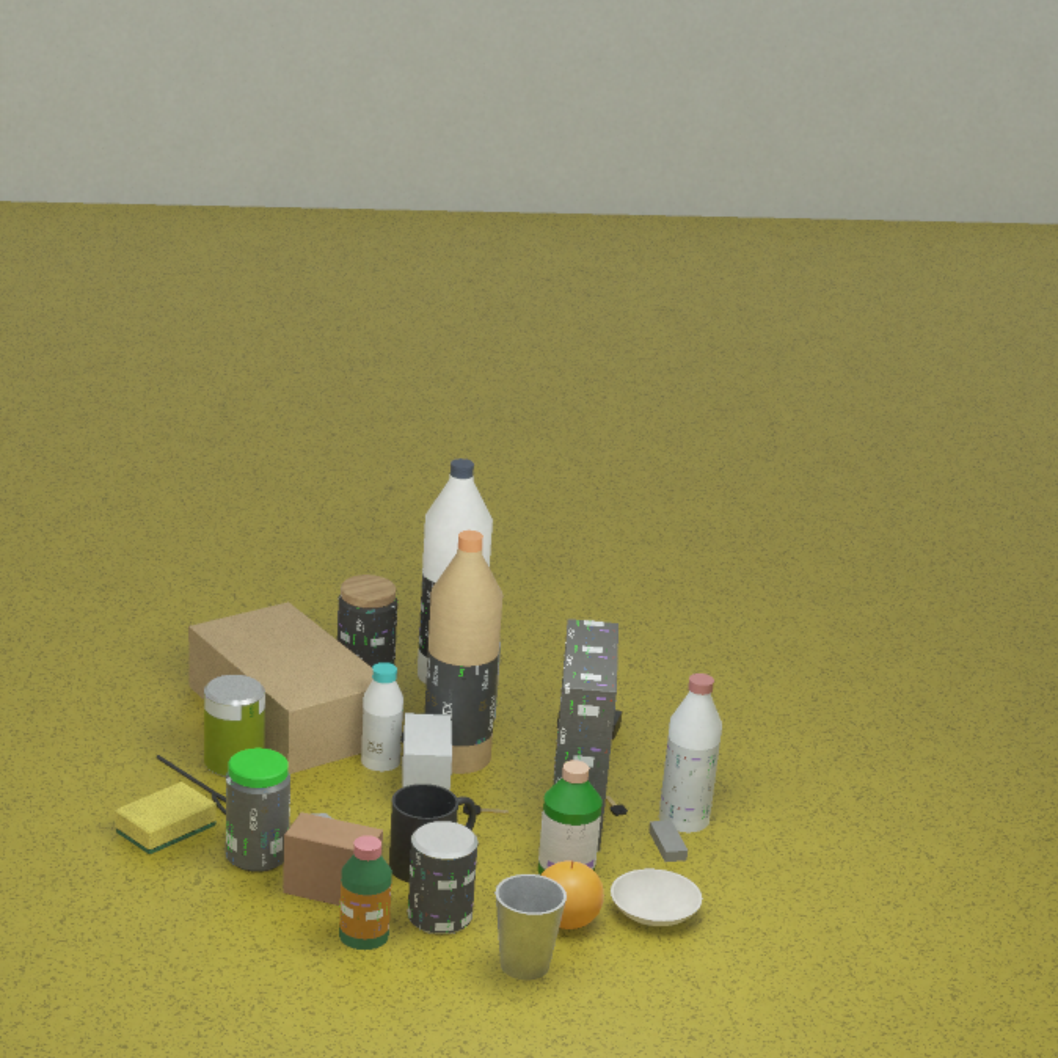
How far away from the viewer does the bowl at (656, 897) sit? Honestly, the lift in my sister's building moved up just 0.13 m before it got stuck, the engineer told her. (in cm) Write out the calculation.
Physical size ≈ 10.3 cm
Edge pixels: (612, 897), (700, 897)
Size in pixels = 700 - 612 = 88 px
Focal length ≈ 2240 px
Distance = focal length × physical size / size in pixels = 2240 × 10.3 / 88 = 262.2 cm
